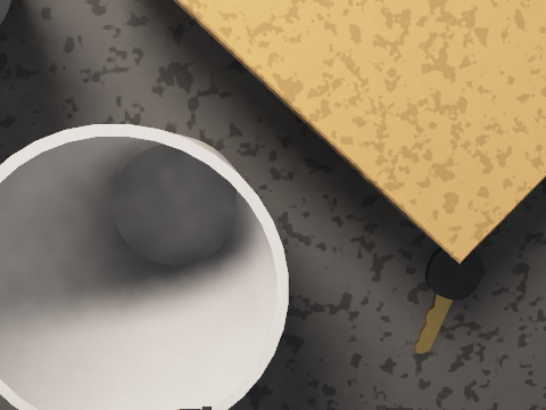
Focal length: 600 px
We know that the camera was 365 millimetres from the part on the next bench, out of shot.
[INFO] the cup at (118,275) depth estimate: 237 millimetres
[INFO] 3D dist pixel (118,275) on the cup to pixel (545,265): 191 millimetres
